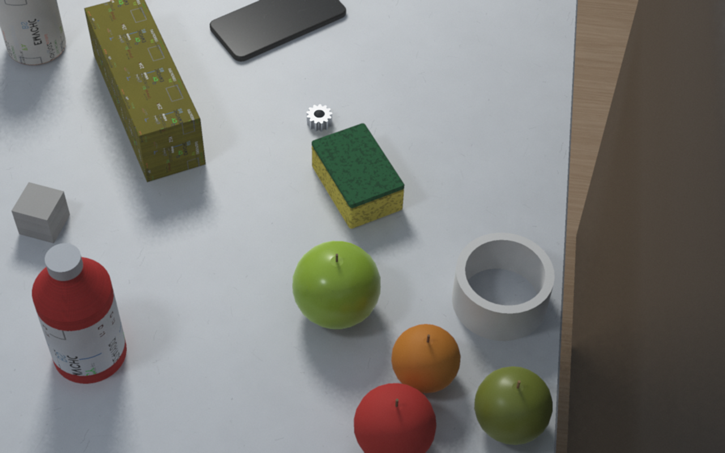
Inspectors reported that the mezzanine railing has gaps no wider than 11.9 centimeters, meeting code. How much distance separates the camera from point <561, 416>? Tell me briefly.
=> 193.5 centimeters or so.
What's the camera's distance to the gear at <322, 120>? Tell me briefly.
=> I'd estimate 134.2 centimeters.
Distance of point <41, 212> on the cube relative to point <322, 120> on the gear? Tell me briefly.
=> 31.2 centimeters
